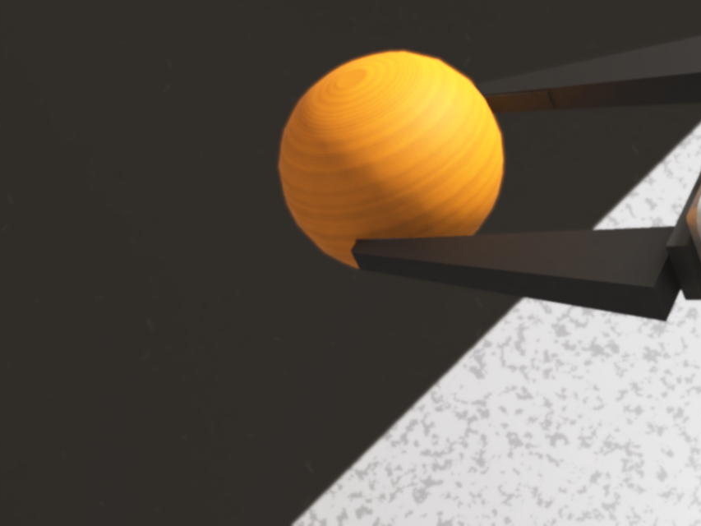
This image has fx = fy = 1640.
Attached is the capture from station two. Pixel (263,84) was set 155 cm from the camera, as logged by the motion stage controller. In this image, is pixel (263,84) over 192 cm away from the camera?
No.
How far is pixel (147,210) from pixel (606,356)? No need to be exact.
It comes to 92 cm.
